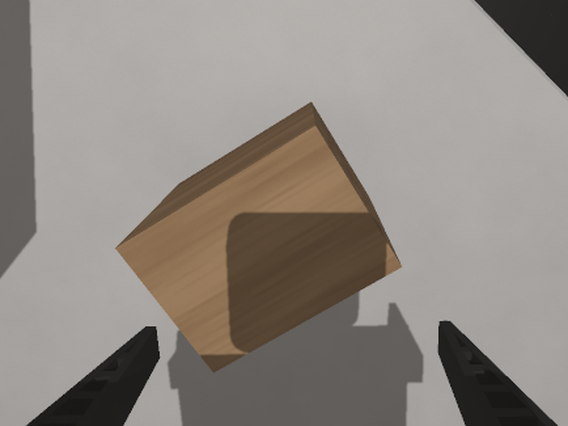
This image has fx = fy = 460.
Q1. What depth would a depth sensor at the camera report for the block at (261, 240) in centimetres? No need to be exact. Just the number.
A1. 14

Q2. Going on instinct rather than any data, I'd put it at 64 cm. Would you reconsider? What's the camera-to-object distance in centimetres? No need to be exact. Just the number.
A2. 14

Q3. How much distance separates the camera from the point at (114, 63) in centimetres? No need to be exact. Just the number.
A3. 20

